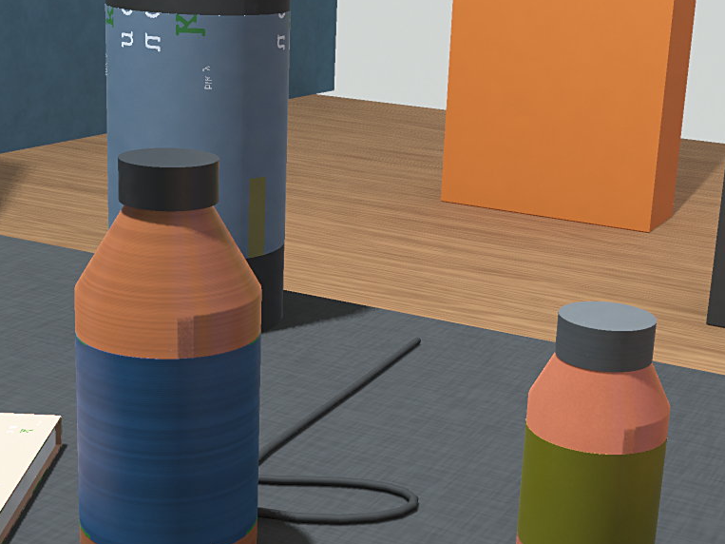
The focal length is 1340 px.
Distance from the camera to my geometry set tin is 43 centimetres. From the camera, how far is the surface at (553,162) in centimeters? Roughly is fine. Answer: approx. 358 centimetres
